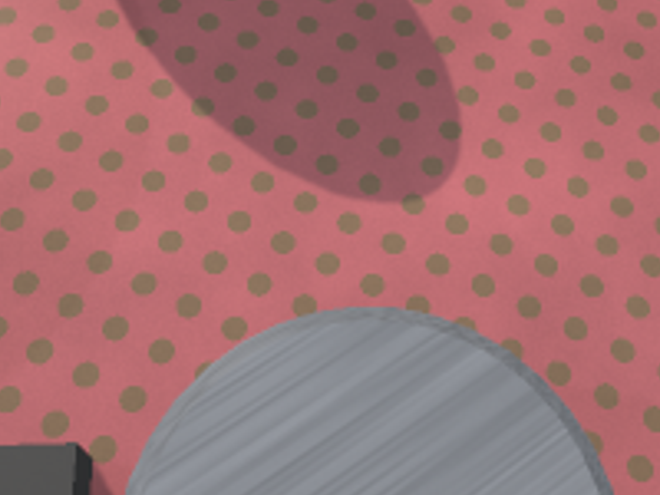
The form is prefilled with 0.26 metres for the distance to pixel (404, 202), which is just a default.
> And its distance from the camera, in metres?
About 0.22 metres.
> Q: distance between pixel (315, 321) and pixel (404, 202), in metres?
About 0.056 metres.
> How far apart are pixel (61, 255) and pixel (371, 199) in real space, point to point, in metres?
About 0.07 metres.
